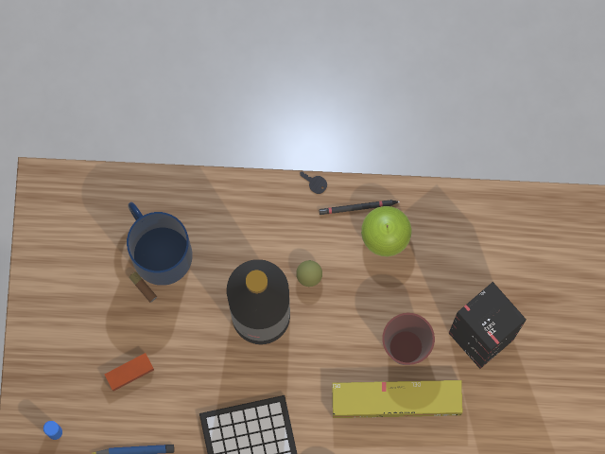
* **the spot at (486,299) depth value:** 3.23 m
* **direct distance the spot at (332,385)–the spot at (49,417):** 0.42 m
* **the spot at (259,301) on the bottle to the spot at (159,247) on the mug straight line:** 0.34 m
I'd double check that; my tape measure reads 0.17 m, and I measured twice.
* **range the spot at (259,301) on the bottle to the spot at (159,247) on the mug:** 0.17 m
